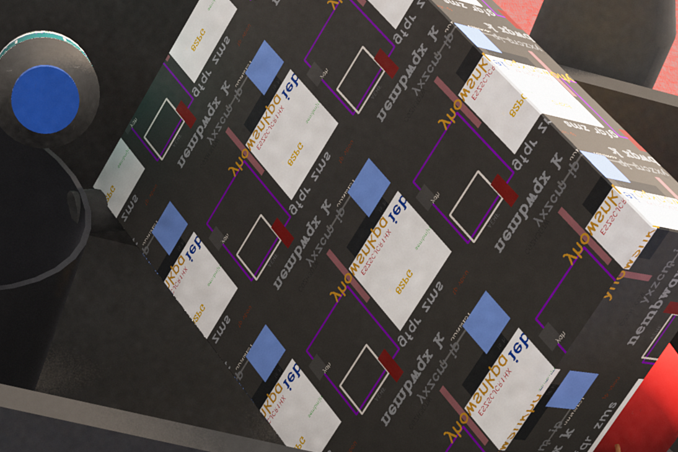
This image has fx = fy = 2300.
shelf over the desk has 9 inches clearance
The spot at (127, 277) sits 49 inches from the camera.
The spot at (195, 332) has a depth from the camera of 48 inches.
